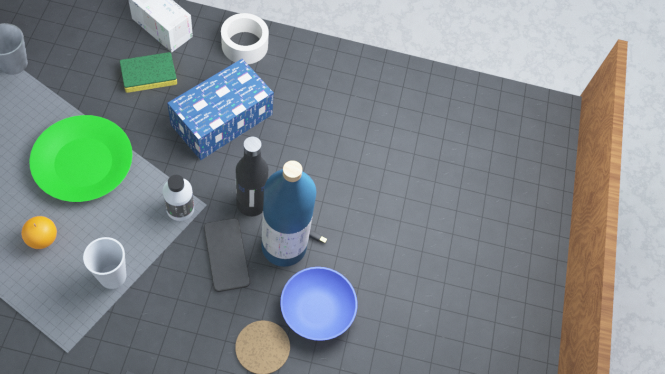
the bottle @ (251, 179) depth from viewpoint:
1.41 m.
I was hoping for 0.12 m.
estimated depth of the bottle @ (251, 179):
1.41 m.
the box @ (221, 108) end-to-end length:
0.2 m.
